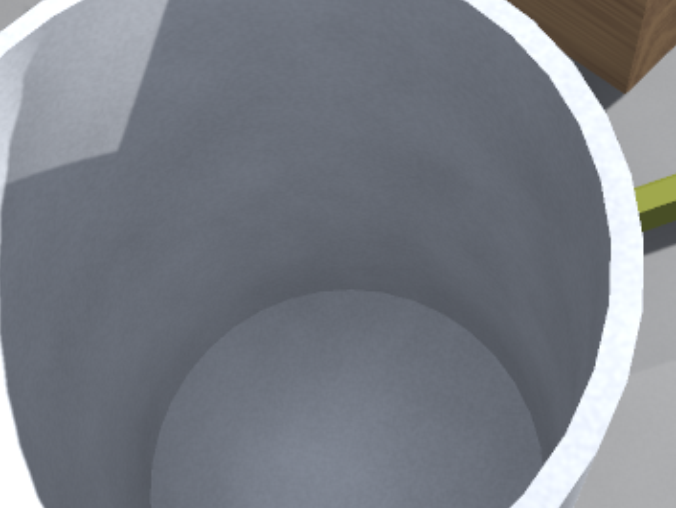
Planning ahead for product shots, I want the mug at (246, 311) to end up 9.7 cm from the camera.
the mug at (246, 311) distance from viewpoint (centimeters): 21.5
